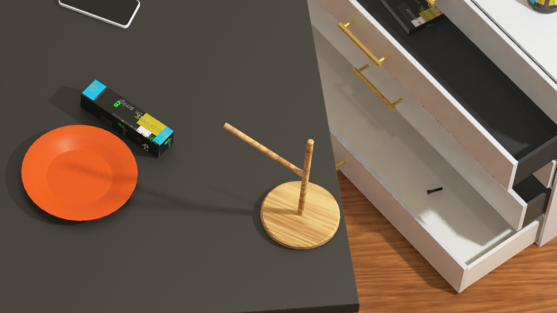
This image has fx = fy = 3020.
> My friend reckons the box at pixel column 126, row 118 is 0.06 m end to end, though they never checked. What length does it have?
Around 0.19 m, longest side.
